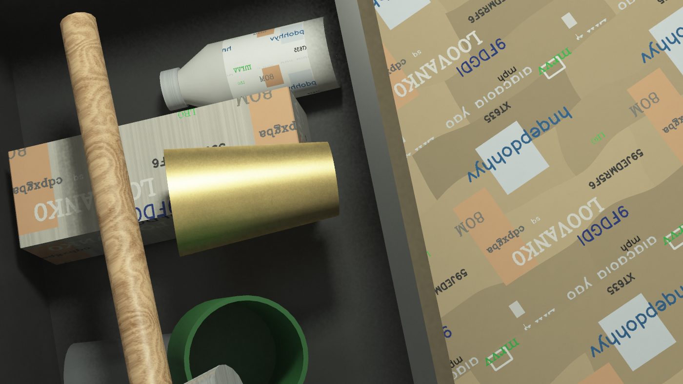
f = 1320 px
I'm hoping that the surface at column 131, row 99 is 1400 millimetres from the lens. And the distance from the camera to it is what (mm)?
About 1011 millimetres.

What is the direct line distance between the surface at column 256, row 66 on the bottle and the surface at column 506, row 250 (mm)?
About 223 millimetres.

